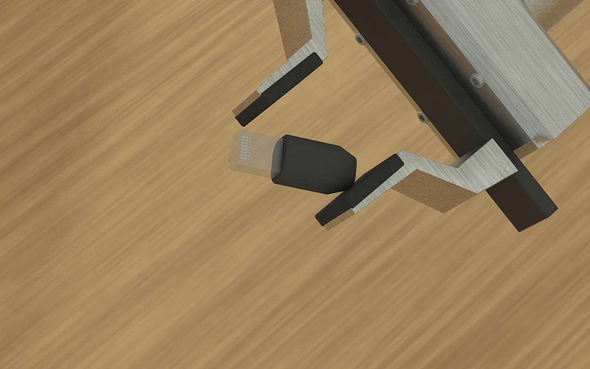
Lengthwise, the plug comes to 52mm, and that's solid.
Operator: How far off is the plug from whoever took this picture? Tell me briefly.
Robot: The plug has a depth from the camera of 806mm.
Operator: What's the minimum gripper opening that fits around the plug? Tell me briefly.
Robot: The true width of the plug is 20mm.
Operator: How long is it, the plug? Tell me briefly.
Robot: The longest visible dimension of the plug is 52mm.
